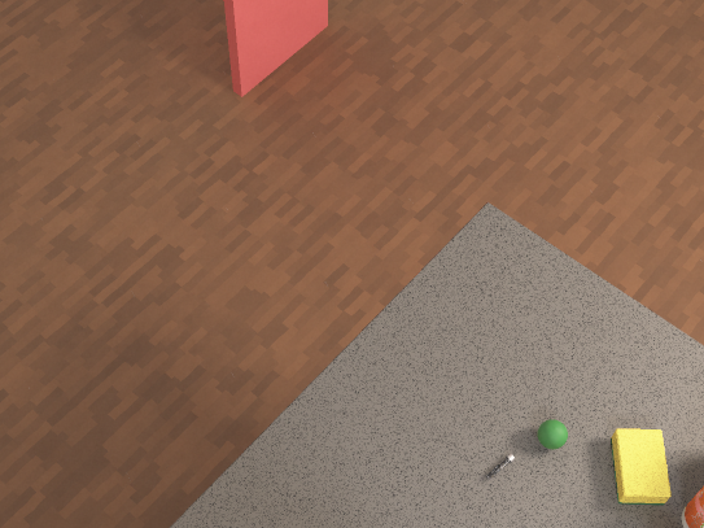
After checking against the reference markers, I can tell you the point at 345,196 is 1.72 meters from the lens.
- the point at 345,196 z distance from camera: 1.72 meters
